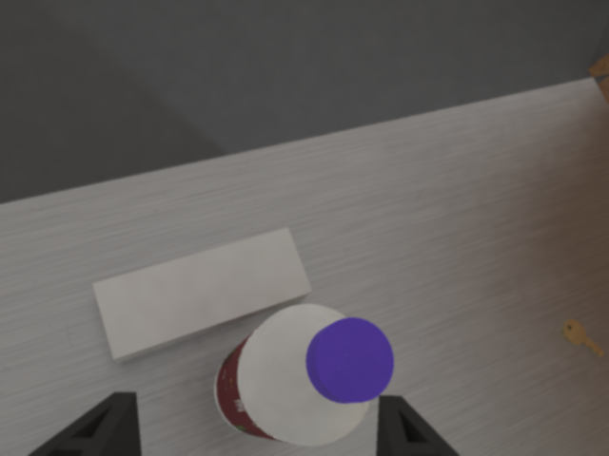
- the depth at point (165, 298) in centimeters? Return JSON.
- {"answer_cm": 34.1}
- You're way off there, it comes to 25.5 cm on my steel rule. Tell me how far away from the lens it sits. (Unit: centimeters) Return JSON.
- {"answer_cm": 25.5}
